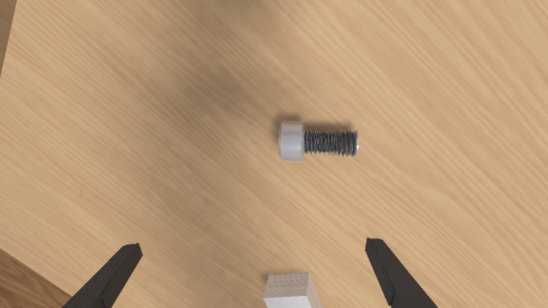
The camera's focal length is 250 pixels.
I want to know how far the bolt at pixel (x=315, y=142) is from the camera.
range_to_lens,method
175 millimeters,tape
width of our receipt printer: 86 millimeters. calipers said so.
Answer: 175 millimeters.
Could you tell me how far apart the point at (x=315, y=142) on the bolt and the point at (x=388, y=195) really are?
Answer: 83 millimeters.
